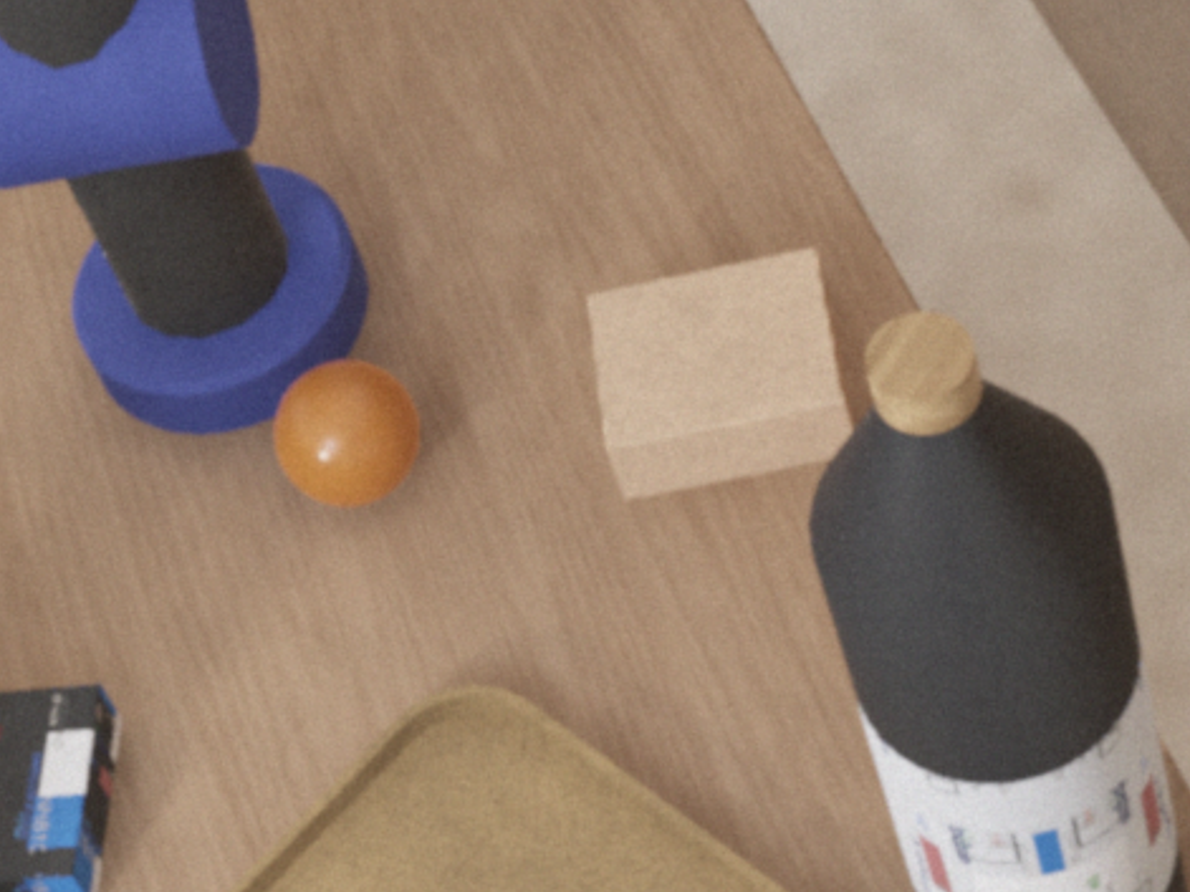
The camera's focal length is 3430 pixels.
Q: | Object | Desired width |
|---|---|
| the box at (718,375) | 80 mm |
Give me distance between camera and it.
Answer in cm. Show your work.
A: Actual size ~ 9.1 cm
Endpoints: (601, 397), (836, 350)
Size in the image = sqrt((836 - 601)**2 + (397 - 350)**2) = 240 px
Distance = focal length * actual size / size in the image = 3430 * 9.1 / 240 = 130.1 cm
